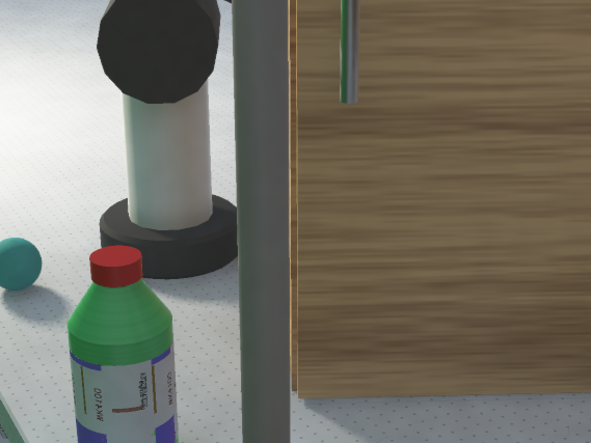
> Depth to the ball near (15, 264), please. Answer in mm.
~939 millimeters.
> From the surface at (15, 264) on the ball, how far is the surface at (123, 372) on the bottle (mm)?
~284 millimeters.
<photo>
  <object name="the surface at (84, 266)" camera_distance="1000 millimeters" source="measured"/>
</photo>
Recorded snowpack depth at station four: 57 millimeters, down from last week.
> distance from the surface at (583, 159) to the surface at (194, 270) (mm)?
~361 millimeters.
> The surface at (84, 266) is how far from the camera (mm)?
1000 millimeters.
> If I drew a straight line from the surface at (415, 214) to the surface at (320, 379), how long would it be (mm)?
~133 millimeters.
